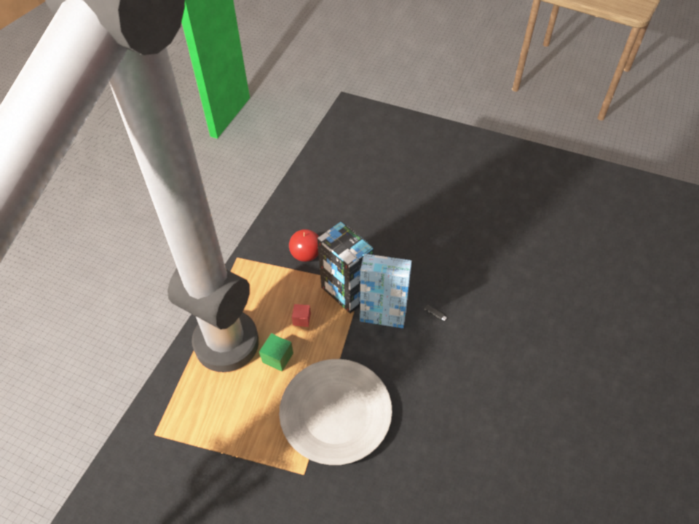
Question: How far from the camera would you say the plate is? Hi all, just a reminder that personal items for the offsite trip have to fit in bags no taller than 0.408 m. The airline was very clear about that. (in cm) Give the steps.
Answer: Real span ≈ 20.0 cm
Edge pixels: (279, 411), (391, 411)
Span in pixels = 391 - 279 = 112 px
Focal length ≈ 630 px
Distance = focal length * real span / span in pixels = 630 * 20.0 / 112 = 112.5 cm
